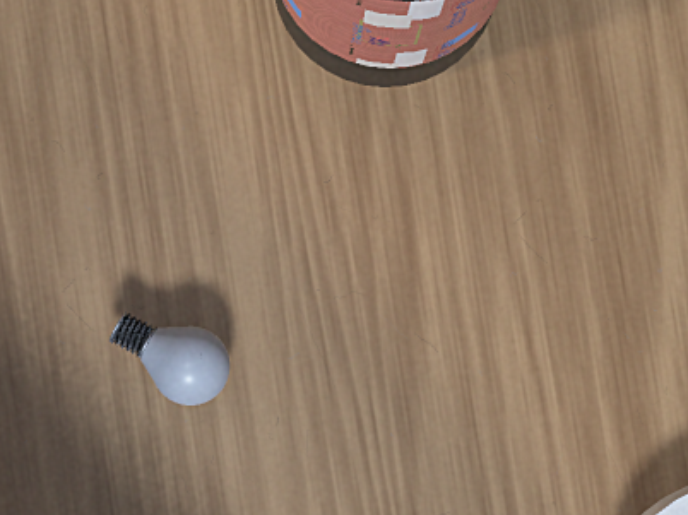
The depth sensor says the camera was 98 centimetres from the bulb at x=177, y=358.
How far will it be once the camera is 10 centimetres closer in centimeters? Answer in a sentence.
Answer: That comes to 88 centimetres.
